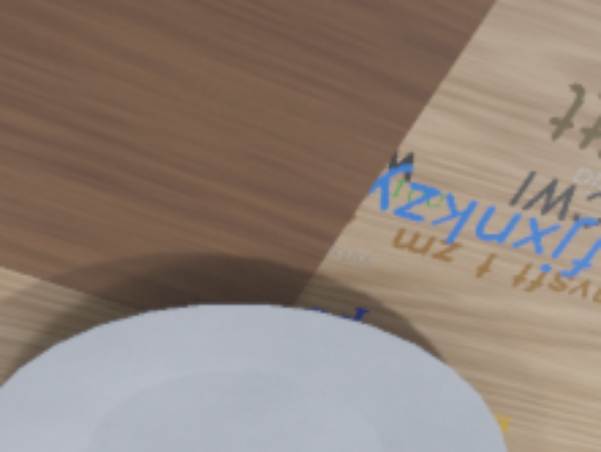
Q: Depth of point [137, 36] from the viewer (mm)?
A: about 271 millimeters
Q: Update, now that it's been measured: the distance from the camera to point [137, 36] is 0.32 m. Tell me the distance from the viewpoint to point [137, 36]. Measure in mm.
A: 320 millimeters
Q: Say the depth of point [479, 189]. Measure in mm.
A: about 386 millimeters
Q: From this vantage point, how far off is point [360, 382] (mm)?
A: about 448 millimeters
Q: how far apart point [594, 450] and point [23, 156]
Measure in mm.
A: about 374 millimeters
